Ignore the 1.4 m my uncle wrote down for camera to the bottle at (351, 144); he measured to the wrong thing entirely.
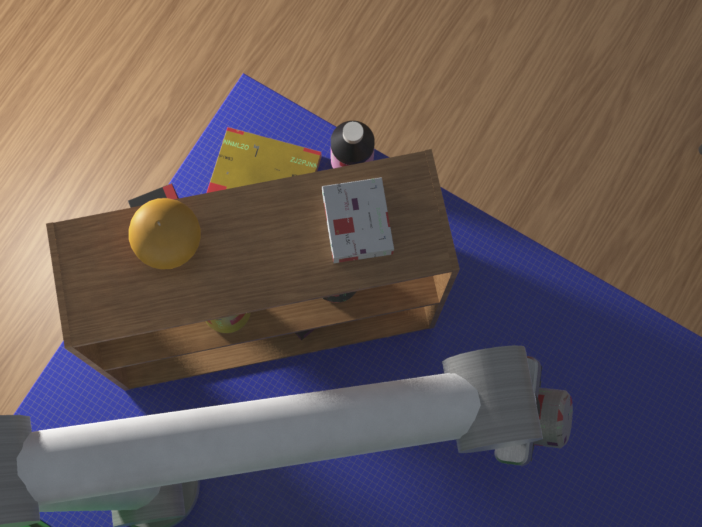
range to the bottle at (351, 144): 1.72 m
